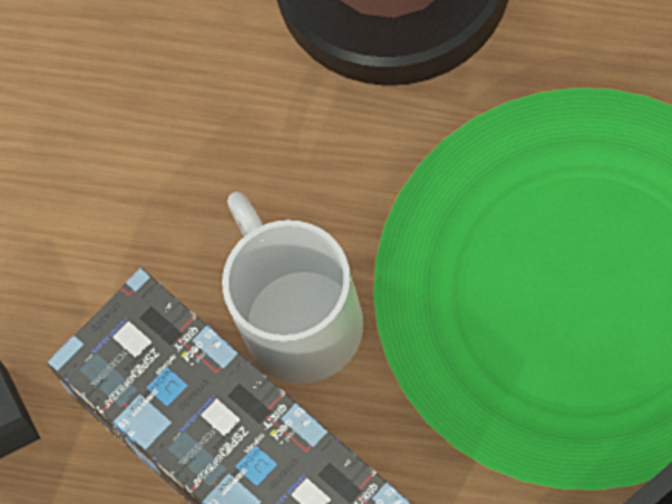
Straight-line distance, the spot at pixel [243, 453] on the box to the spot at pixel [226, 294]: 9 cm.
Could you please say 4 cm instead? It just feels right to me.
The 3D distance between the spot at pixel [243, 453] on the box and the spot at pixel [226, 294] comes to 9 cm.
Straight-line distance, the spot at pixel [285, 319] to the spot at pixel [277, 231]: 7 cm.
